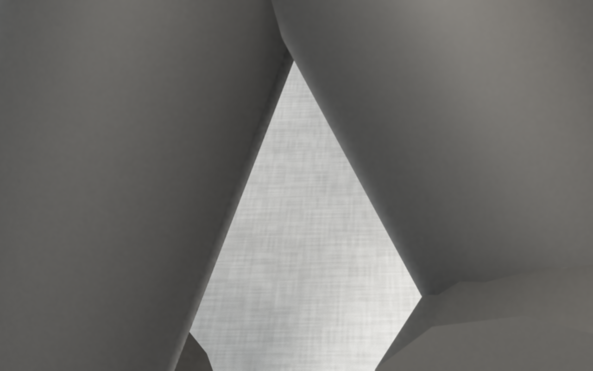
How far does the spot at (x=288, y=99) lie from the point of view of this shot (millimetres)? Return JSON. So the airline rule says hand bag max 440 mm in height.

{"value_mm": 811}

